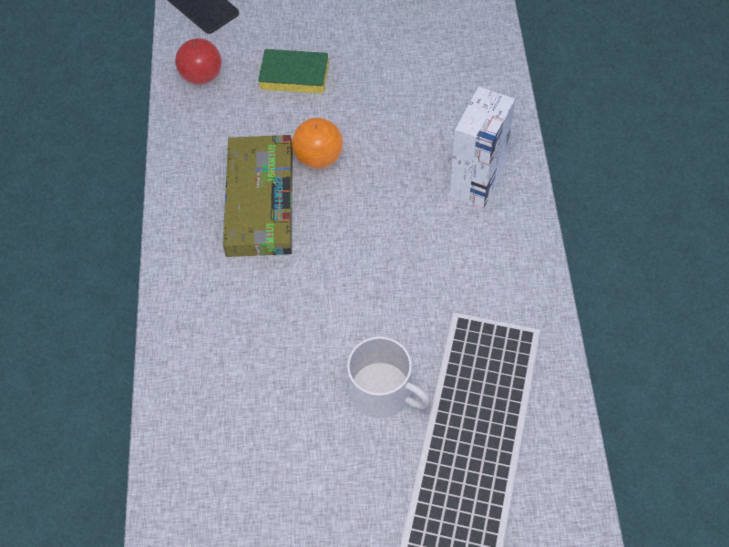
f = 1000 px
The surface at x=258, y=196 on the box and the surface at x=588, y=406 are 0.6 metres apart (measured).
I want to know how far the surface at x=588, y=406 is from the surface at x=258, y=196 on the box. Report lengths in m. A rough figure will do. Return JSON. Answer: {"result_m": 0.6}
